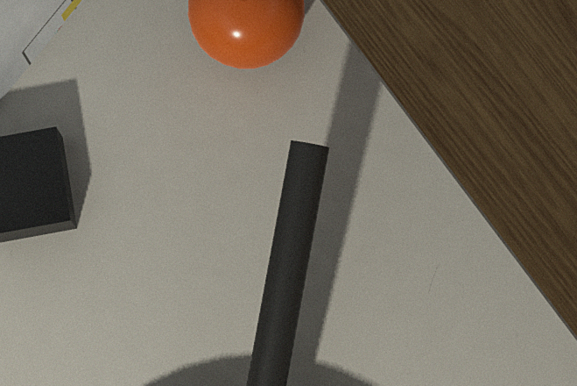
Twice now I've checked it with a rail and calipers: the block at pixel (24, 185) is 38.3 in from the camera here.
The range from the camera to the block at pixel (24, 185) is 38.3 in.
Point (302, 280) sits 36.4 in from the camera.
